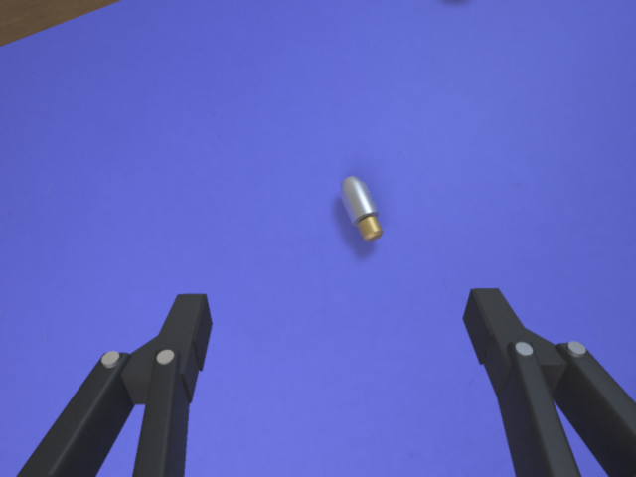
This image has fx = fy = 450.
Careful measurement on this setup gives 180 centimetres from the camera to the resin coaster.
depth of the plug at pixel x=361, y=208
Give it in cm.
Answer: 27.7
